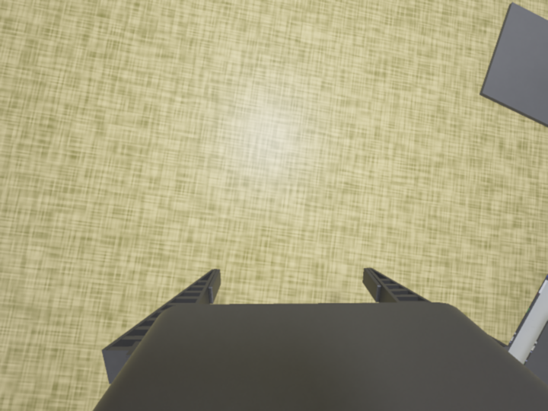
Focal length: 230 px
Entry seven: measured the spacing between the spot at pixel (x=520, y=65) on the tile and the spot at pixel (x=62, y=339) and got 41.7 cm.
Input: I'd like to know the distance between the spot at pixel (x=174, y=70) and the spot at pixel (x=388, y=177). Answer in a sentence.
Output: The Euclidean distance from the spot at pixel (x=174, y=70) to the spot at pixel (x=388, y=177) measures 18.5 cm.
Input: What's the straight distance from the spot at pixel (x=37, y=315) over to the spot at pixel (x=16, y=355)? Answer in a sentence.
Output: Measured point to point, the spot at pixel (x=37, y=315) and the spot at pixel (x=16, y=355) are 2.8 cm apart.
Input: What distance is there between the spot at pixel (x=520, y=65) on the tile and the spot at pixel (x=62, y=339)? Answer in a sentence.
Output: The straight-line distance between the spot at pixel (x=520, y=65) on the tile and the spot at pixel (x=62, y=339) is 41.7 cm.
